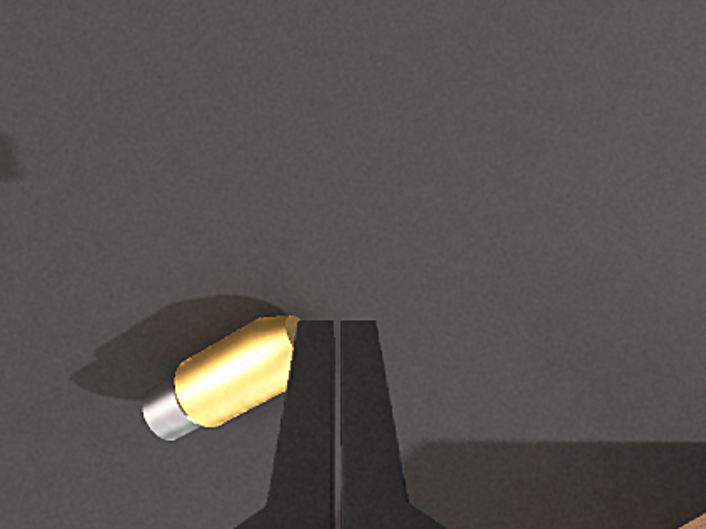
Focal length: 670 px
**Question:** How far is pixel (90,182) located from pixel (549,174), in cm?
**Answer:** They're about 9 centimetres apart.

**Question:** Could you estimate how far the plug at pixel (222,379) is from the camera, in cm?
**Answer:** Approximately 14.4 centimetres.

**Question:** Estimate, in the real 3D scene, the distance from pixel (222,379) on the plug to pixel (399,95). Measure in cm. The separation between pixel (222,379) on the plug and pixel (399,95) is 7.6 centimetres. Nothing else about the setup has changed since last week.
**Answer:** Straight line: 7.6 centimetres.

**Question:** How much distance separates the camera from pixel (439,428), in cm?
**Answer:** It's 19.4 centimetres away.

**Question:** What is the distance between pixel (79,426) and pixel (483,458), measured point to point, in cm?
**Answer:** Straight line: 11.8 centimetres.

